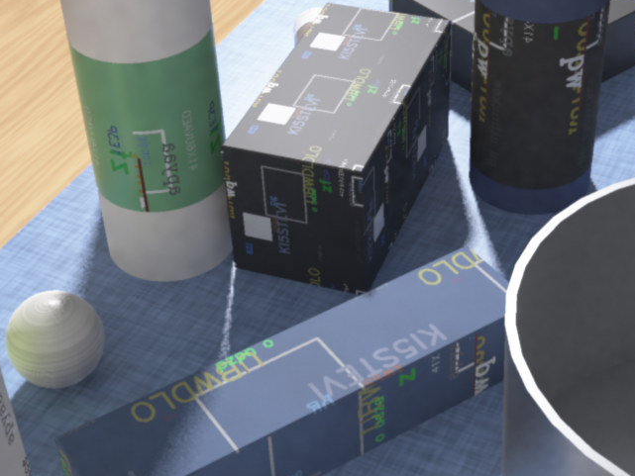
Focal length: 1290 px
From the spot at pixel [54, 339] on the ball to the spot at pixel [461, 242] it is 19.4 cm.
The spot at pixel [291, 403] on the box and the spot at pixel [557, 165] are 19.2 cm apart.
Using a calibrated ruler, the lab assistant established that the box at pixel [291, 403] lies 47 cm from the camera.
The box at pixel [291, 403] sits 47 cm from the camera.
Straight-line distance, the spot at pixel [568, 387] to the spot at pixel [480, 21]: 16.4 cm.
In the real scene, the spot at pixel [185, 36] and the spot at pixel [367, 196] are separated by 10 cm, point to point.
